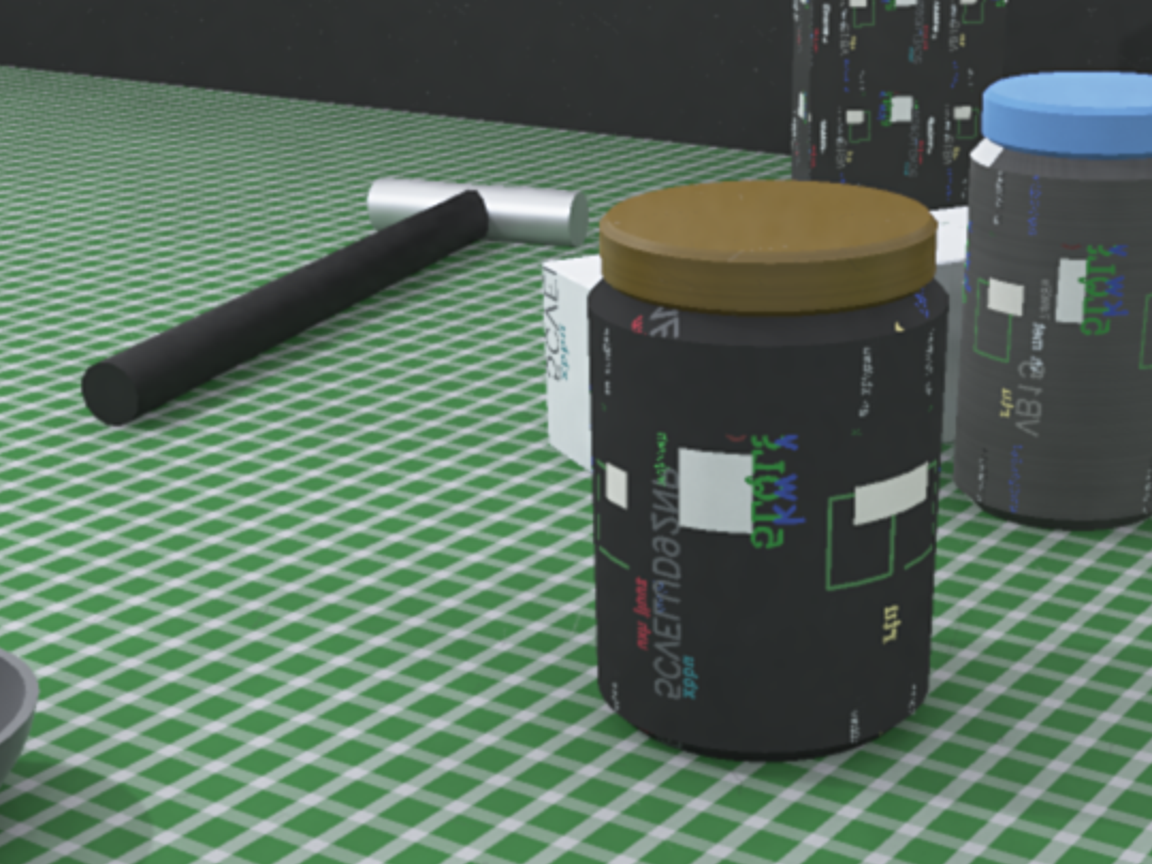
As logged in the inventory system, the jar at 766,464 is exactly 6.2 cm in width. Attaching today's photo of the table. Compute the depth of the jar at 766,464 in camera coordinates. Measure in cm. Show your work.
True span ≈ 6.2 cm (from the question)
Opposite edges: (592, 471), (939, 471)
Span in pixels = 939 − 592 = 347 px
Focal length ≈ 2030 px
Distance from the camera = focal length × true span ÷ span in pixels = 2030 × 6.2 ÷ 347 = 36.3 cm
